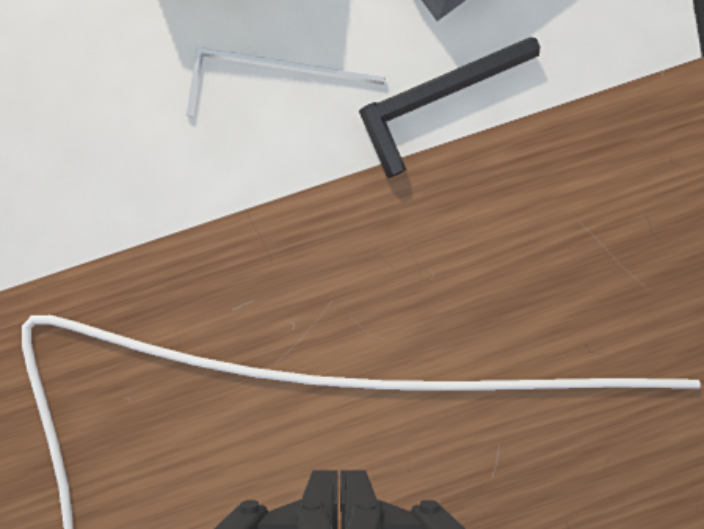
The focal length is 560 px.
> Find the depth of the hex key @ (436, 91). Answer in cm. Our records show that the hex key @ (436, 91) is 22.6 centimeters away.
22.6 cm, as you mentioned.
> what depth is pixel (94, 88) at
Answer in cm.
22.9 cm.
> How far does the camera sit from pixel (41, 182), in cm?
22.8 cm.
